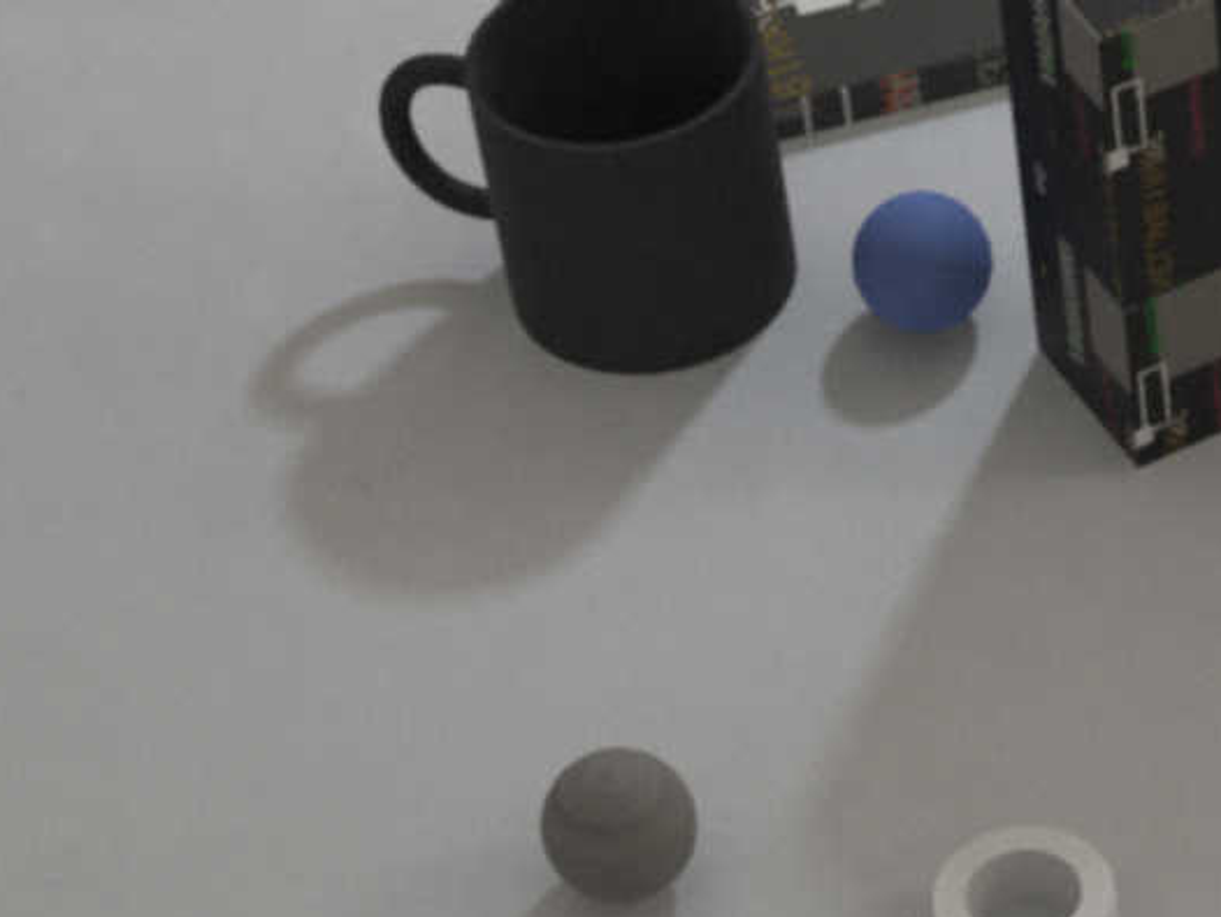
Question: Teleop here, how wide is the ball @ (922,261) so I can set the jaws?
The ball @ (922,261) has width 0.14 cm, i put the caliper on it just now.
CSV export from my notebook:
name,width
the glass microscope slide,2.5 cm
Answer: About 4 cm, going by the photo. Is 0.14 cm a typo?

